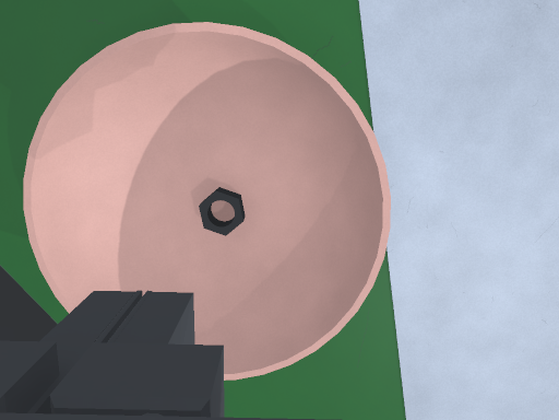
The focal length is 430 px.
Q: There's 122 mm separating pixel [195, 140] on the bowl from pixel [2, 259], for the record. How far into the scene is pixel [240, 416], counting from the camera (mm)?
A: 244 millimetres
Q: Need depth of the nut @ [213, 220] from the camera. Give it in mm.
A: 207 millimetres
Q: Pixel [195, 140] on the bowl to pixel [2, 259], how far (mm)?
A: 122 millimetres
